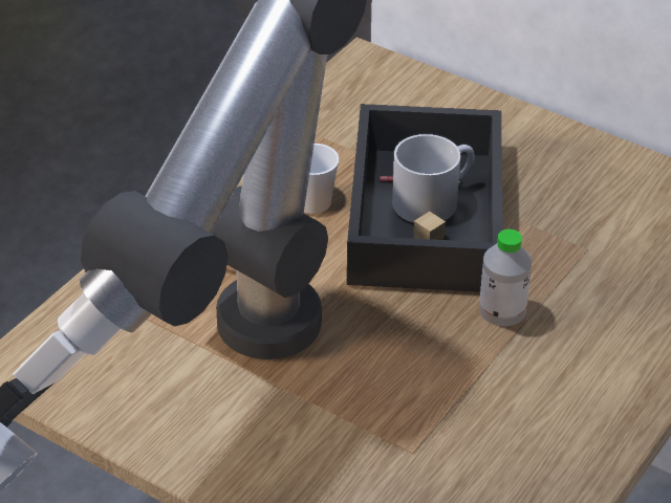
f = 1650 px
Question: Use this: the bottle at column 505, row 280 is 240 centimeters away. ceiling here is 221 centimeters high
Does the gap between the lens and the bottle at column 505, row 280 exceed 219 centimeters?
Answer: yes

